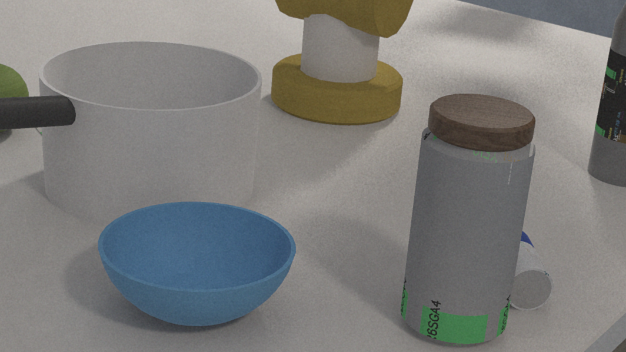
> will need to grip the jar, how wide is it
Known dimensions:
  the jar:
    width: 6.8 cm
6.8 cm
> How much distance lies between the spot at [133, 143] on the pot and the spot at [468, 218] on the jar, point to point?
26 cm
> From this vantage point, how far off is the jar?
65.3 cm
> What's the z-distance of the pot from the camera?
77.9 cm
